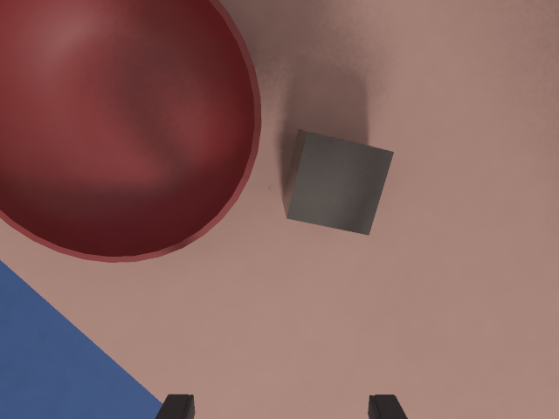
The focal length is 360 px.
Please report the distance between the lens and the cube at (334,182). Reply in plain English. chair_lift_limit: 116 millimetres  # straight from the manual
It's 163 millimetres away.
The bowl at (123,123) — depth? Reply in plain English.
About 187 millimetres.
